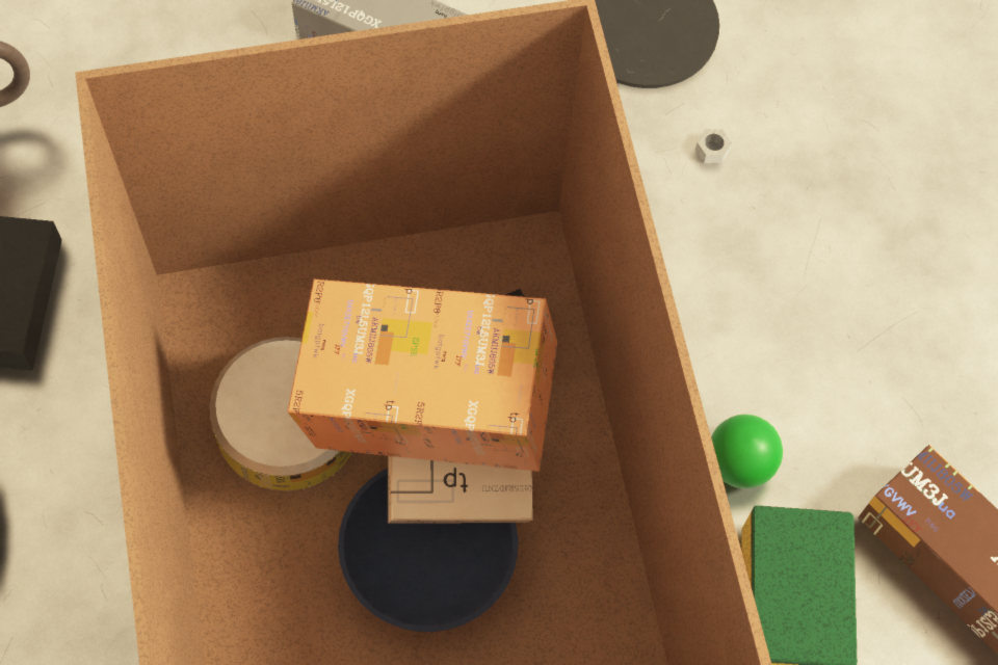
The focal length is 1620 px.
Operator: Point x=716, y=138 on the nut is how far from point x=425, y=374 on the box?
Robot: 321 mm.
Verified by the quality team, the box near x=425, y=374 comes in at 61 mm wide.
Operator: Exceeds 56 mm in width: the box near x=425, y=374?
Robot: Yes.
